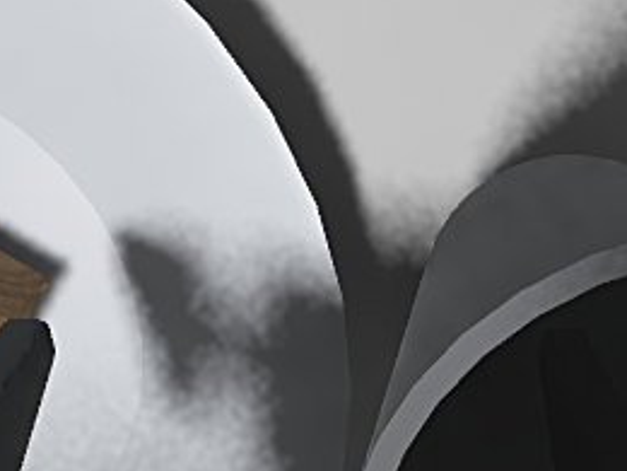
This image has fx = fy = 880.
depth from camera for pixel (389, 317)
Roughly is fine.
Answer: 0.18 m
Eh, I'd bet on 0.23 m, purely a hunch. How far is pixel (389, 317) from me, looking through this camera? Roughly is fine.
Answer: 0.18 m
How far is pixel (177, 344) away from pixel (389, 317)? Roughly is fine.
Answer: 0.04 m
